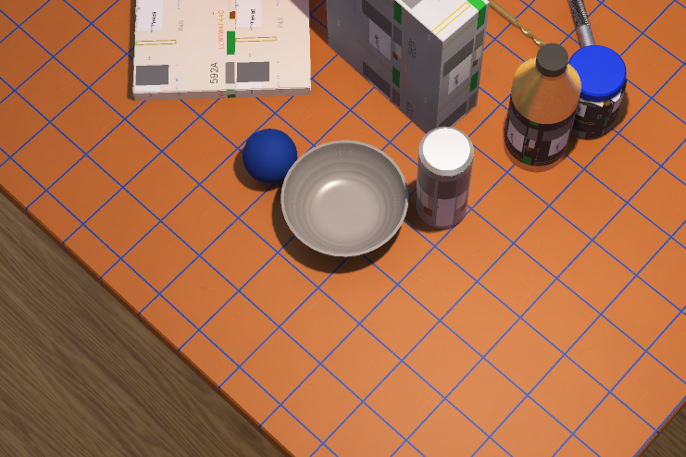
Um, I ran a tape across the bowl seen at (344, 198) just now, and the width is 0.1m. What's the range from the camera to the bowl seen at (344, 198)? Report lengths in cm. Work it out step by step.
True size = 10.0 cm (given)
Edges: (301, 155), (387, 241)
Apparent size = √((387 - 301)² + (241 - 155)²) = 122 px
Focal length ≈ 1610 px
Depth = focal length · true size / apparent size = 1610 · 10.0 / 122 = 132.0 cm
